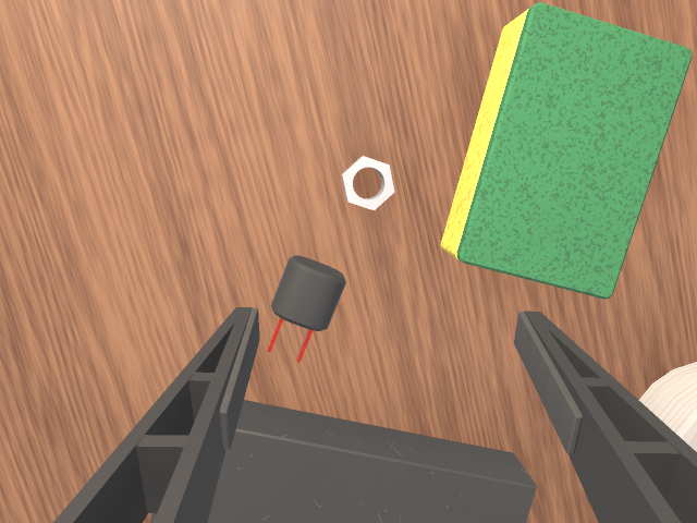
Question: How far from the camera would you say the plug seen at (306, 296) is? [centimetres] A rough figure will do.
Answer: 22 centimetres

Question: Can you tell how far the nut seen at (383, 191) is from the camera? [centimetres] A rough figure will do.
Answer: 23 centimetres

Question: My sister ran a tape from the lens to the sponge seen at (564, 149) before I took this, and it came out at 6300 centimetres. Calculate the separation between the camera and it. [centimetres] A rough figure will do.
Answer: I think there's been a mix-up: it looks like 21 centimetres, not 6300 centimetres.

